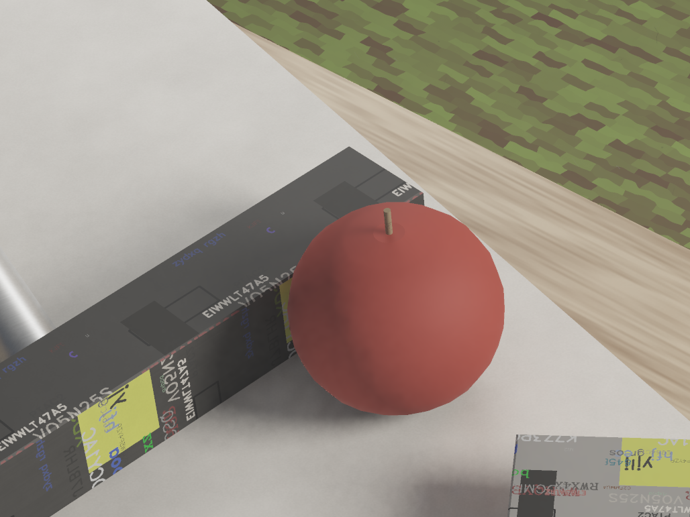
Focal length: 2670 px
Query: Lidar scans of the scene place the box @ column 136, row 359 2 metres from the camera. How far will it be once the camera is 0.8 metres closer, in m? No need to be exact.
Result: 1.2
